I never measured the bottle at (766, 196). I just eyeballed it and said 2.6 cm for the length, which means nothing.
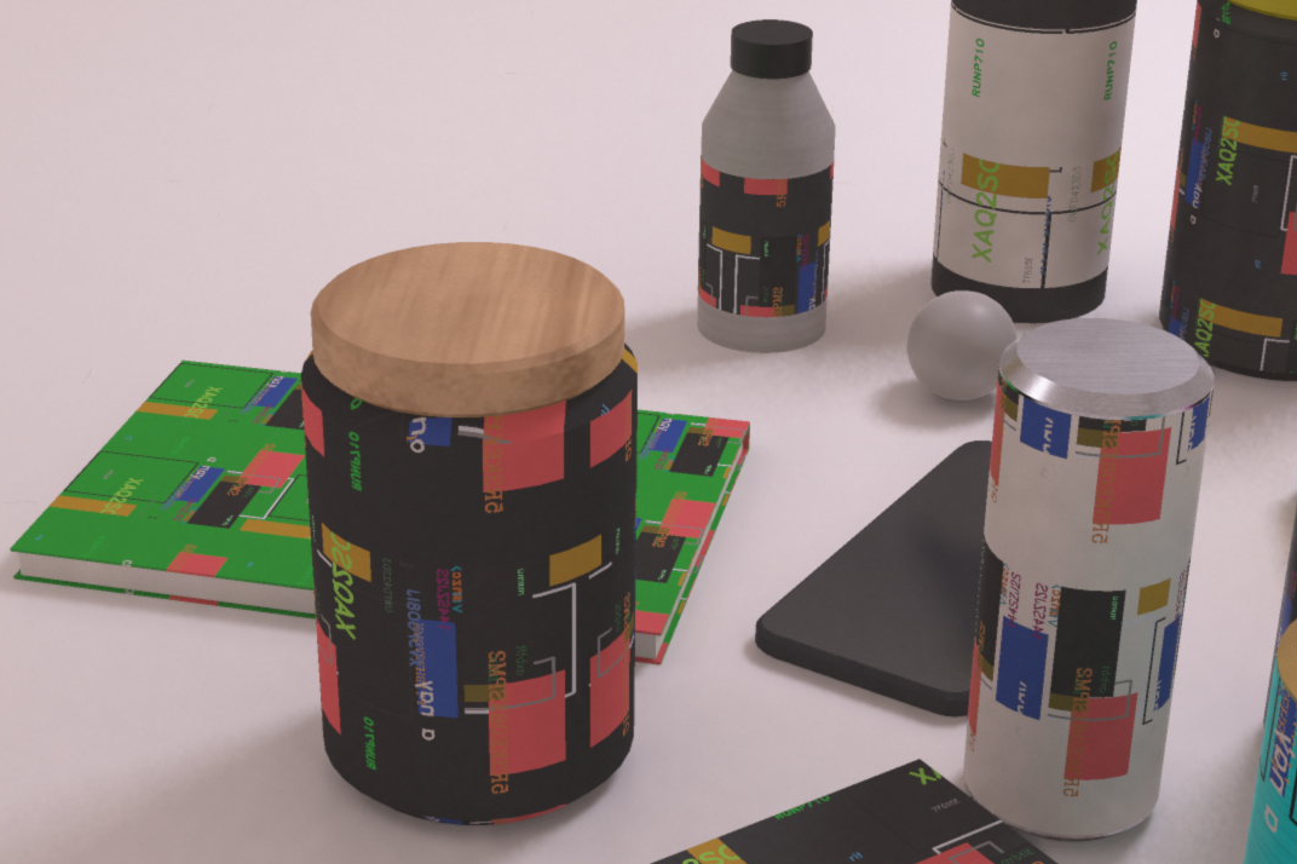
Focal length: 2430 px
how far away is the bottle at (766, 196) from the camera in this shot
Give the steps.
Real span: about 12.5 cm
Endpoints: (759, 353), (773, 20)
Span in the image = sqrt((773 - 759)^2 + (353 - 20)^2) = 333 px
Depth = focal length * real span / span in the image = 2430 * 12.5 / 333 = 91.2 cm
